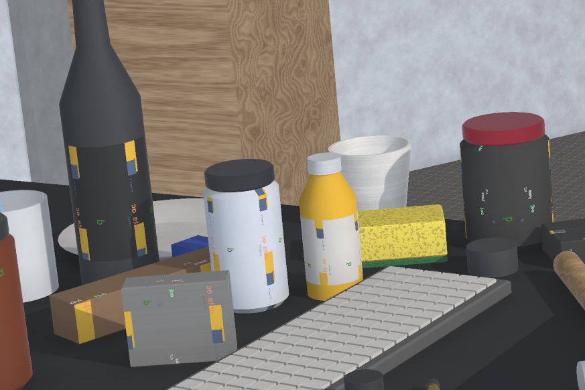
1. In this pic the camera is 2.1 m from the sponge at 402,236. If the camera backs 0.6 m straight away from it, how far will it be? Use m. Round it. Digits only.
2.7
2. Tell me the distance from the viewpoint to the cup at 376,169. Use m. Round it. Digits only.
2.2
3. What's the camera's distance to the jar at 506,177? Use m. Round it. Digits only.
2.1
